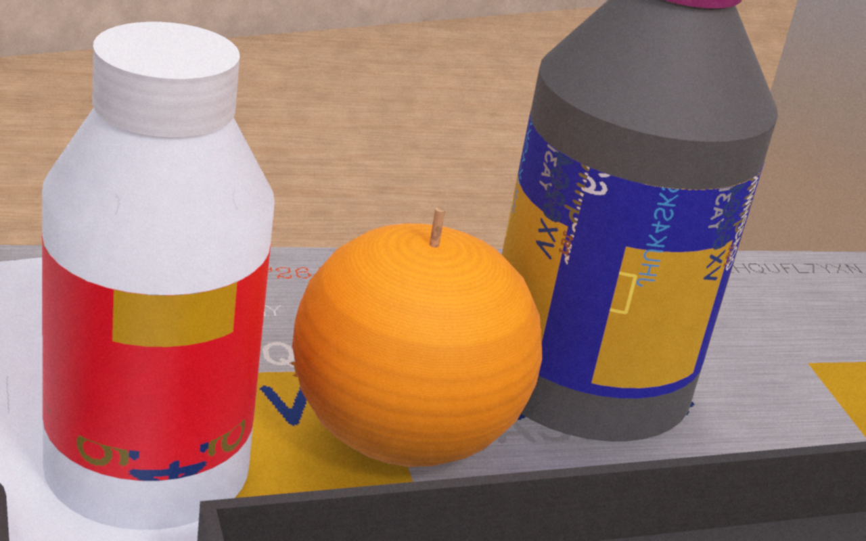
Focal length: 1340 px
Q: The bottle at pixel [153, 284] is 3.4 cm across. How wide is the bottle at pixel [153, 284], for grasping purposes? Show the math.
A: Physical span ≈ 3.4 cm (given)
Answer: 3.4 cm
